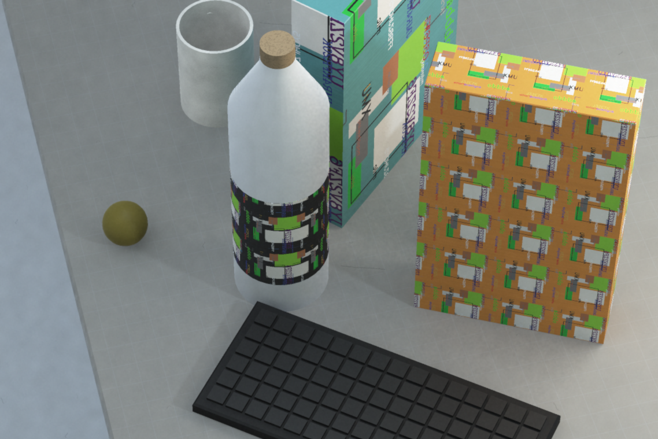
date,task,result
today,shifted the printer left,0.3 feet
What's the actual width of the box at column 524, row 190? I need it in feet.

0.6 feet

